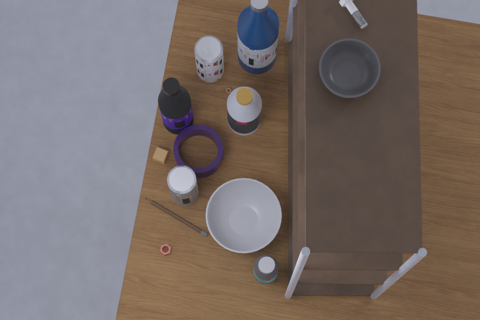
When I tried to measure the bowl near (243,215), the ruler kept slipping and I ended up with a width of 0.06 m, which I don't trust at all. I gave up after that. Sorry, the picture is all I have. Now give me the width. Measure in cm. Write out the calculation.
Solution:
Distance: about 213.1 cm
Endpoints: (216, 189), (269, 242)
Apparent size = sqrt((269 - 216)^2 + (242 - 189)^2) = 75 px
Focal length: about 1130 px
Real size = distance * apparent size / focal length = 213.1 * 75 / 1130 = 14.1 cm
